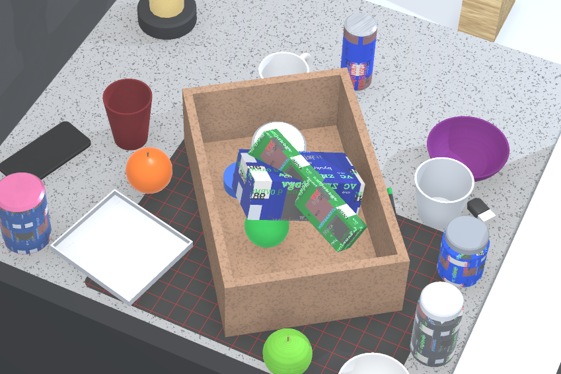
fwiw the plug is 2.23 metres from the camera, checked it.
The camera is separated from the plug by 2.23 metres.
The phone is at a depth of 2.32 metres.
